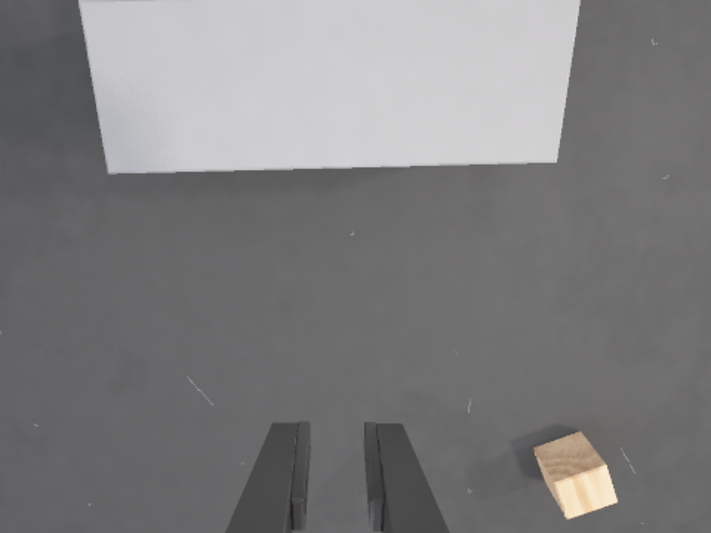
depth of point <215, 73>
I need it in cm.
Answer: 14.7 cm
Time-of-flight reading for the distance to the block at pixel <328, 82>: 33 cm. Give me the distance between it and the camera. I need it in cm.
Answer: 33 cm
